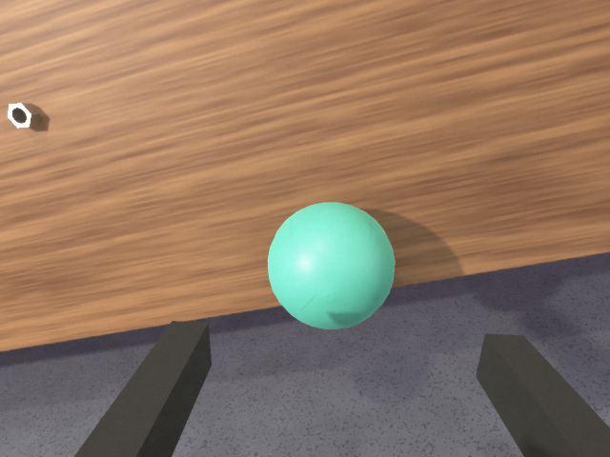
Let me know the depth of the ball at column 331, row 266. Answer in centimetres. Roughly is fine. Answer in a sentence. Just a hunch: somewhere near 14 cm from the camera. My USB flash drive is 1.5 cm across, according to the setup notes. The camera is 15 cm from the ball at column 331, row 266.
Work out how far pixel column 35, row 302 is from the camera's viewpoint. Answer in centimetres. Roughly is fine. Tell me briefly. Approximately 25 cm.
